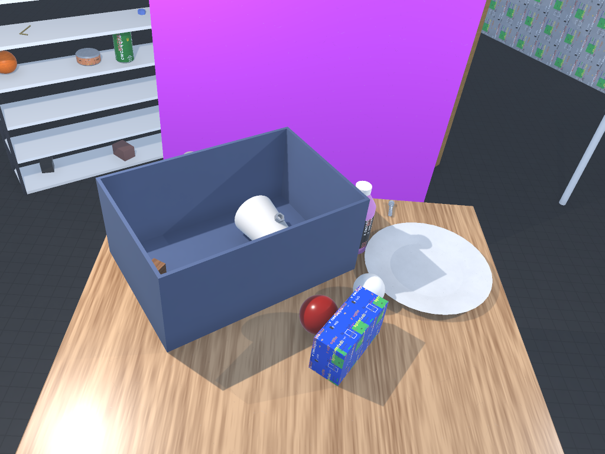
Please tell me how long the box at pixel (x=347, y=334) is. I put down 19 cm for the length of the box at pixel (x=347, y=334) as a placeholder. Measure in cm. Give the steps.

Distance ≈ 85.5 cm
Opposite edges: (317, 372), (376, 295)
Span in the image = √((376 − 317)² + (372 − 295)²) = 97 px
Focal length ≈ 540 px
True span = distance × span in the image ÷ focal length = 85.5 × 97 ÷ 540 = 15.4 cm
